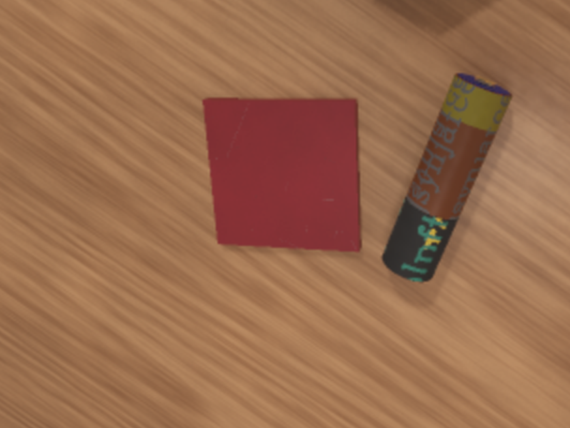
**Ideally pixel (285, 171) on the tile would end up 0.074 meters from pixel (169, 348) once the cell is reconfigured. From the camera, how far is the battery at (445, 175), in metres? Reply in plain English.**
Roughly 0.179 meters from the viewpoint.

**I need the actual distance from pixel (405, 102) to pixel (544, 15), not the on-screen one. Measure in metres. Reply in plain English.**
It comes to 0.049 meters.

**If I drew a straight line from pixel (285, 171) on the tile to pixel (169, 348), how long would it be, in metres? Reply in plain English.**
0.094 meters or so.

